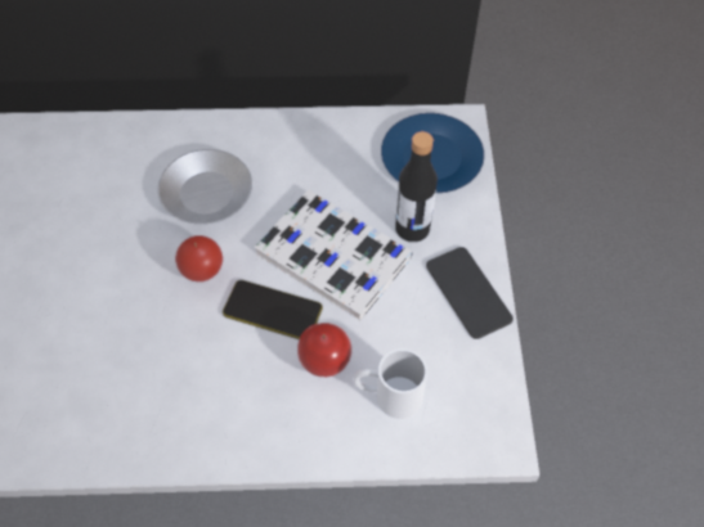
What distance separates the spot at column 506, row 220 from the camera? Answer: 2.53m.
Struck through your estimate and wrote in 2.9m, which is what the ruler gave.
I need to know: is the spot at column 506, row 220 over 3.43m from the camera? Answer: Nope.
